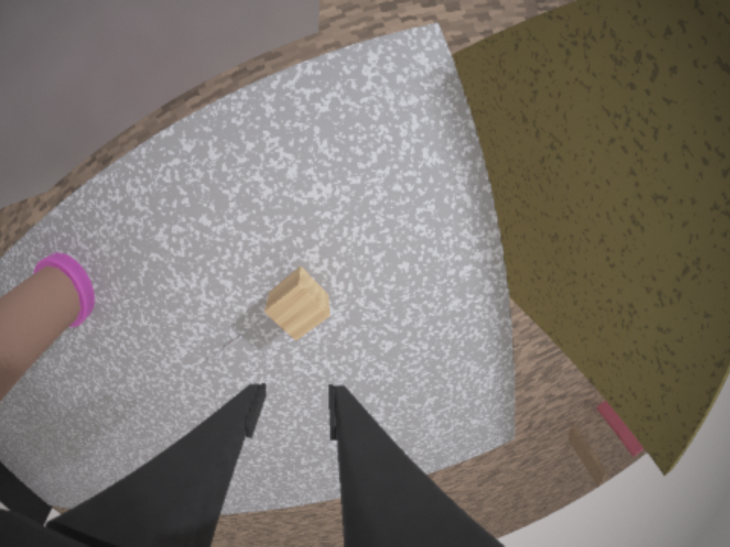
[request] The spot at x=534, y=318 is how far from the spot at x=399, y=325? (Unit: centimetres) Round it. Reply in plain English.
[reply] 53 centimetres
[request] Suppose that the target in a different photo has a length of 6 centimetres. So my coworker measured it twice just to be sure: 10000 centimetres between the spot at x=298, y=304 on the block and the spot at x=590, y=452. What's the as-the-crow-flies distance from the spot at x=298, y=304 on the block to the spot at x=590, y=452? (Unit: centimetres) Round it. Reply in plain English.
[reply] 10000 centimetres can't be right. It looks like about 264 centimetres.
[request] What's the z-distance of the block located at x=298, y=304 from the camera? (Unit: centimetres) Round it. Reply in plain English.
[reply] 28 centimetres, roughly.
